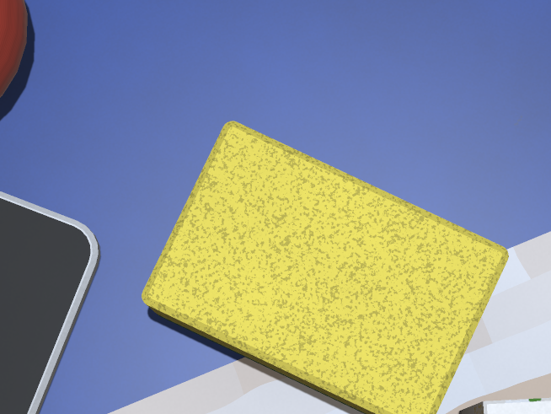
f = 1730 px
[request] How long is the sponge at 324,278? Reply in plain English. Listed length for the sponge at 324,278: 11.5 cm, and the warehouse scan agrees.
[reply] The span of the sponge at 324,278 along its longest direction is 11.5 cm.
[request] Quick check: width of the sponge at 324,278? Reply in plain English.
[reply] The true width of the sponge at 324,278 is 7.6 cm.
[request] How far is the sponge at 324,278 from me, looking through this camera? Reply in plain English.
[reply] The sponge at 324,278 is at a depth of 62.8 cm.
